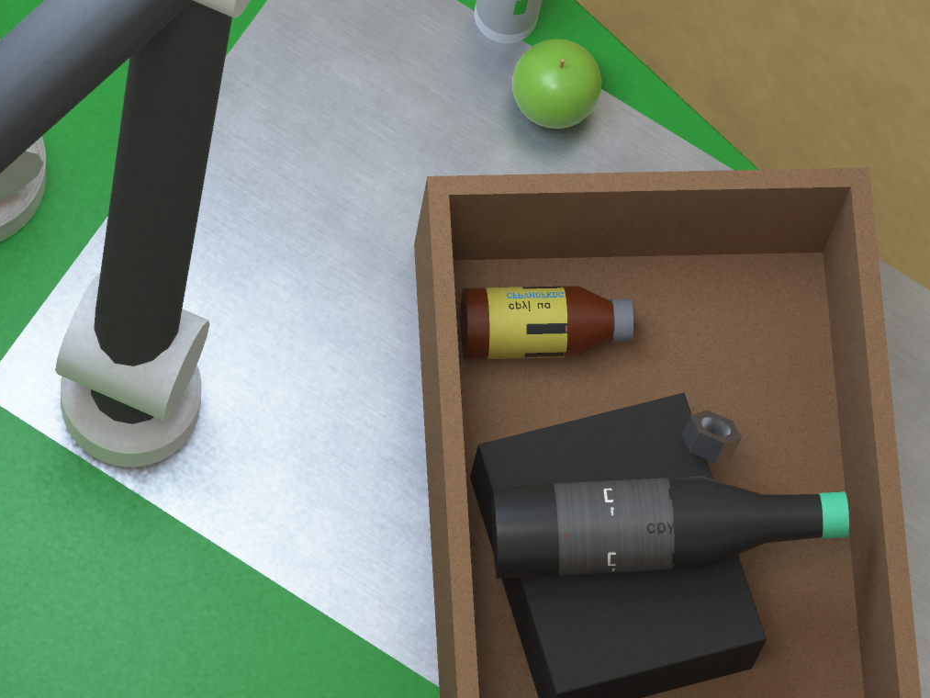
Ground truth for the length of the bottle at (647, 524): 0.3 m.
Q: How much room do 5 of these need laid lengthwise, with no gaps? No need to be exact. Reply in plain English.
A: It works out to 1.5 m.
